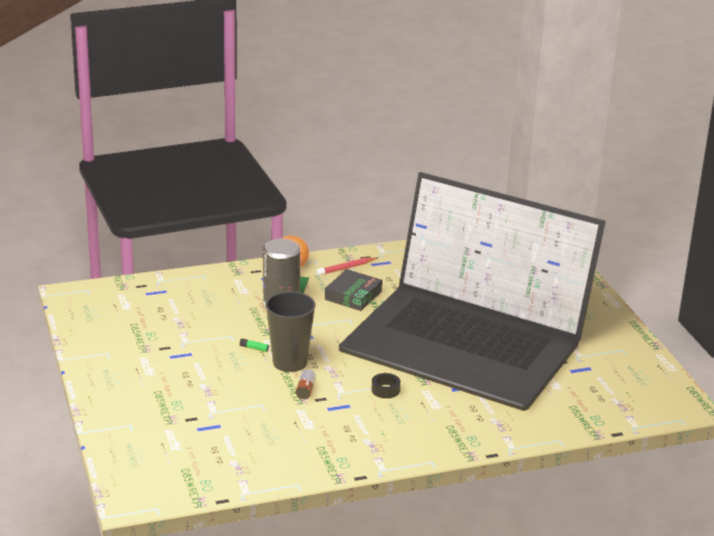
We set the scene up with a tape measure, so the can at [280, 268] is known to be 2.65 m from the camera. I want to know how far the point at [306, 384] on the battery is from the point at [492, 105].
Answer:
3.14 m.
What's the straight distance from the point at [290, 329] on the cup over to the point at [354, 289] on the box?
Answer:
0.27 m.
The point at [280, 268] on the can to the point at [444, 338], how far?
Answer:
0.31 m.
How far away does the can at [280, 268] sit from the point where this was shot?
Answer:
2.65 m.
